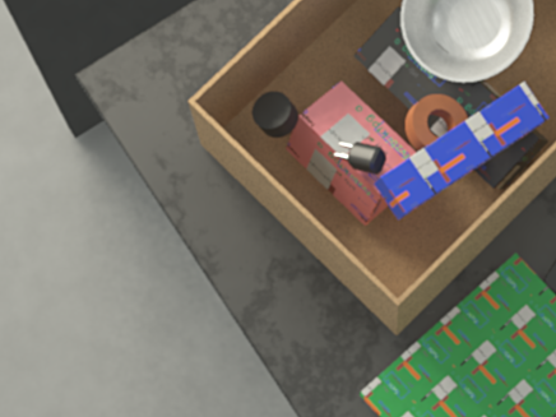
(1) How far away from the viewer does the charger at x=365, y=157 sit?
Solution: 7 ft
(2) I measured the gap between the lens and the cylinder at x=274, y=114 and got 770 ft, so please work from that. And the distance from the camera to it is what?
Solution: 770 ft can't be right. It looks like about 8 ft.
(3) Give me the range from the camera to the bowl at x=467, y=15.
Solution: 8 ft
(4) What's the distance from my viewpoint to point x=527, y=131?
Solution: 7 ft
